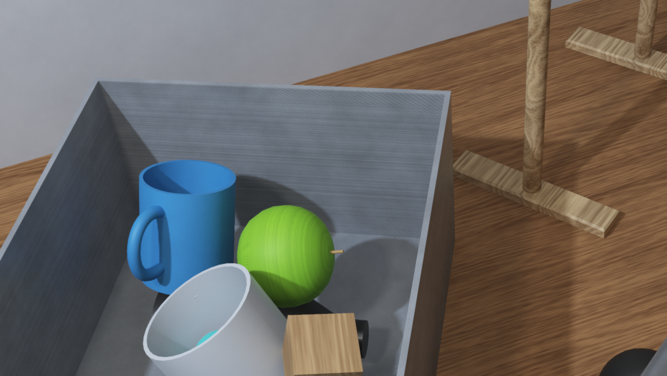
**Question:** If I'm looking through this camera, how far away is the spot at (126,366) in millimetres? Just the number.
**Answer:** 867

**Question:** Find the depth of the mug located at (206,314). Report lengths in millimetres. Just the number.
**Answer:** 772

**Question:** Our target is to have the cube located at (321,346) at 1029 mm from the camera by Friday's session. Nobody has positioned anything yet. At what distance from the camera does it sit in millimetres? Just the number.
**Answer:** 672

